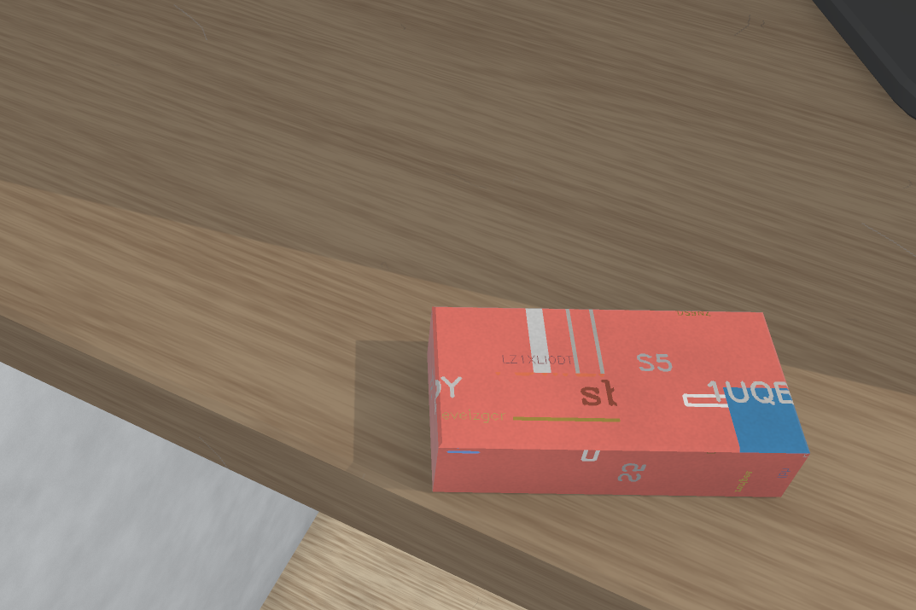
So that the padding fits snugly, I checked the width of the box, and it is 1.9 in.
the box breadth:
1.9 in.
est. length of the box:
3.5 in.
